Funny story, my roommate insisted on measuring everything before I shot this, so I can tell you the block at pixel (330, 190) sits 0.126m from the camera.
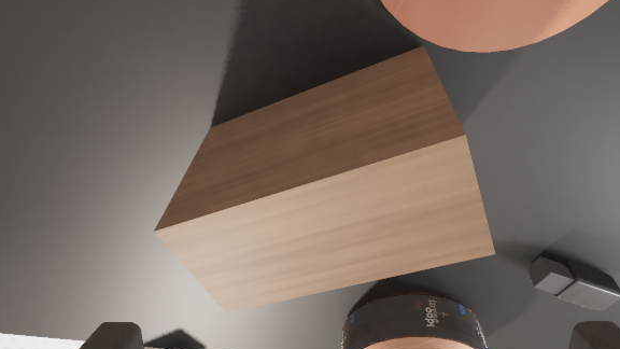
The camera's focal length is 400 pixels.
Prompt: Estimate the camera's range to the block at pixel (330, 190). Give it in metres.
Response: 0.126m

